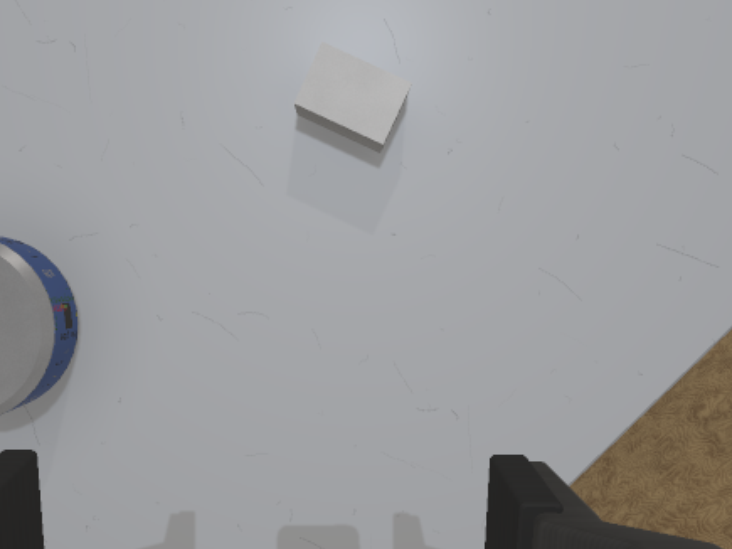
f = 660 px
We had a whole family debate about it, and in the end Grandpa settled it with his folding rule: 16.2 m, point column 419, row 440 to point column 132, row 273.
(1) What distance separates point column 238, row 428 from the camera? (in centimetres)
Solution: 31.5 cm
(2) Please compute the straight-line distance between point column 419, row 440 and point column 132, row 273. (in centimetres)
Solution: I think there's been a mix-up: it looks like 16.2 cm, not 16.2 m.
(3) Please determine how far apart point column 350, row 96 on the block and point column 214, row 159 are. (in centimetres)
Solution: 7.3 cm
